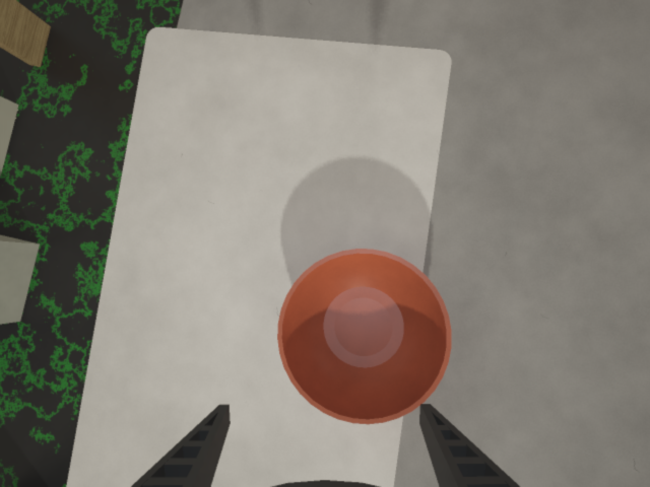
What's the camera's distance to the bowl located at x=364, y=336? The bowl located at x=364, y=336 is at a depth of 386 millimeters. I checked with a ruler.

That's 386 millimeters.

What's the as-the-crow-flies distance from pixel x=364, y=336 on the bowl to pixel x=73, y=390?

It comes to 1845 millimeters.

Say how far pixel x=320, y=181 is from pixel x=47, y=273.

I get 1866 millimeters.

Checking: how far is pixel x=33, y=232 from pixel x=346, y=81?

I get 1946 millimeters.

